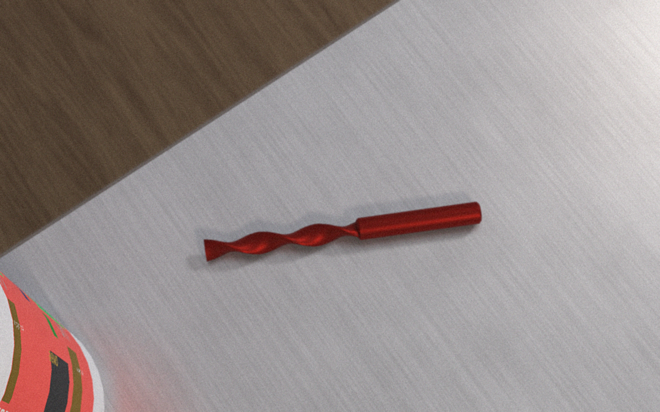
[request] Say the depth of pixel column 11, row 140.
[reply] 110.3cm.
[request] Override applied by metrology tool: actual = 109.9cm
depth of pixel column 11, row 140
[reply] 109.9cm.
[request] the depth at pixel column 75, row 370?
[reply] 29.5cm.
